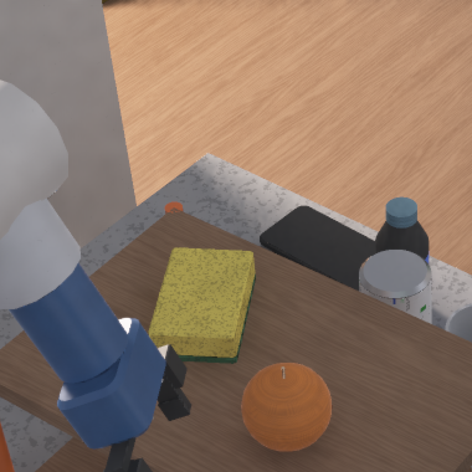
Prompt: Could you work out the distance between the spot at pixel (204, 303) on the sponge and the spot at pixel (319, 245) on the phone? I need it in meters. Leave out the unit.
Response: 0.36

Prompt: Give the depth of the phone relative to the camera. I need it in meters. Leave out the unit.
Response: 1.59

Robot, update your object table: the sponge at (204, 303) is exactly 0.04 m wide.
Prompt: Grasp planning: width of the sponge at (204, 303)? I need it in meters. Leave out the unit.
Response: 0.04

